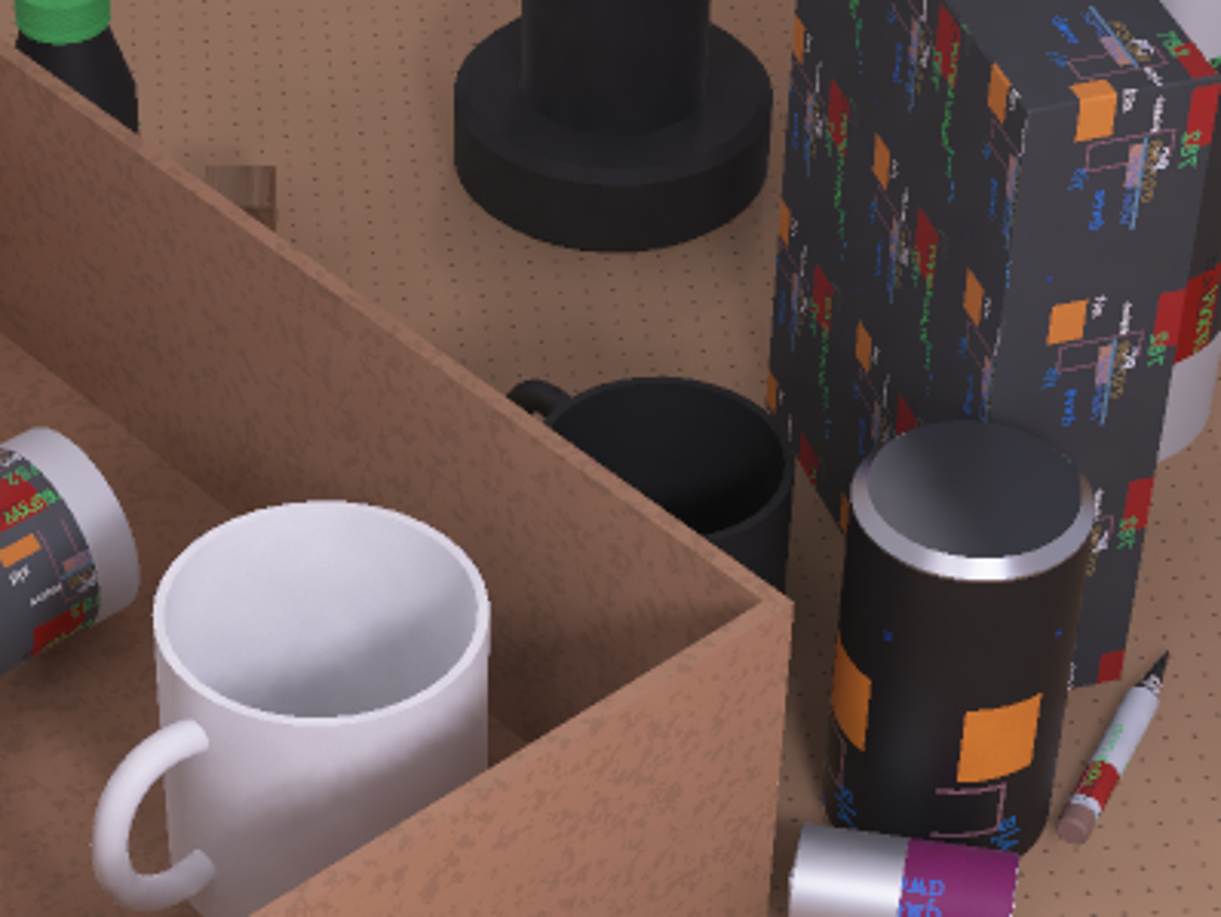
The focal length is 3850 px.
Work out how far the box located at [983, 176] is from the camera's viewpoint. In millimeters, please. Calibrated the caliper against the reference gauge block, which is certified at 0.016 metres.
1038mm
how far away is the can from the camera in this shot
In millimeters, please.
1034mm
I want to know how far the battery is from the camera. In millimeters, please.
1061mm
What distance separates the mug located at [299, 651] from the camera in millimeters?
1115mm
